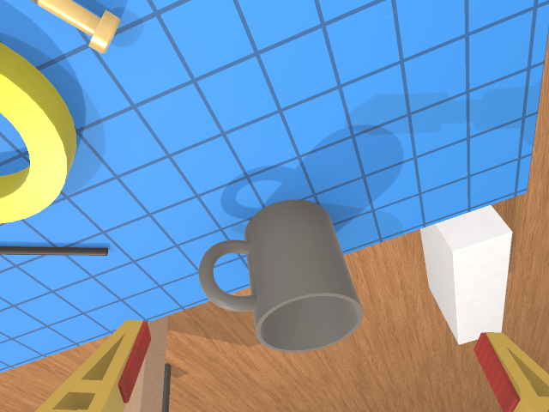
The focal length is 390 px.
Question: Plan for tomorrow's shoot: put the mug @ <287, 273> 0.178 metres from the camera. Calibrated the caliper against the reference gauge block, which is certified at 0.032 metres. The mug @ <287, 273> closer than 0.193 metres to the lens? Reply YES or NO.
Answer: NO

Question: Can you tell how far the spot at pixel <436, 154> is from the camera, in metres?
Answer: ~0.284 metres

